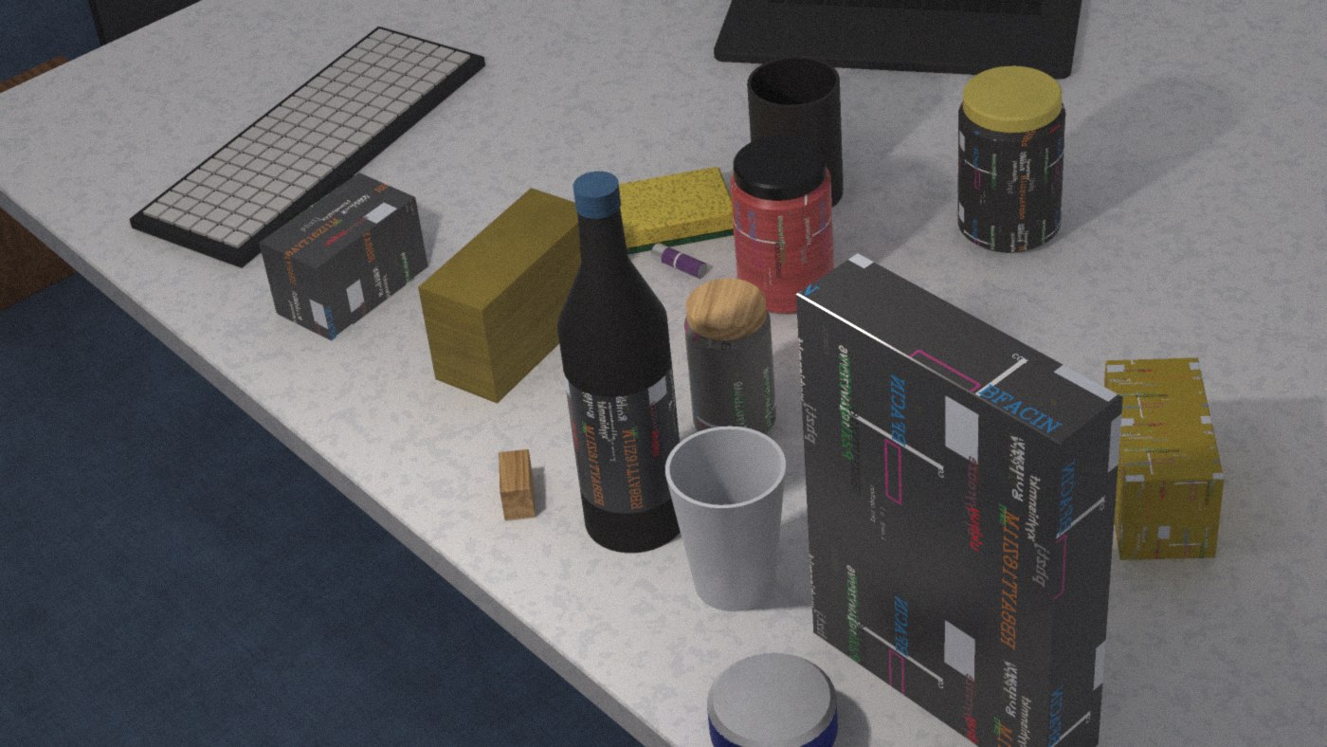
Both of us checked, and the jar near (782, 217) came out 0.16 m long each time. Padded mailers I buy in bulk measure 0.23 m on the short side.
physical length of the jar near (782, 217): 0.16 m
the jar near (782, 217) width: 0.09 m
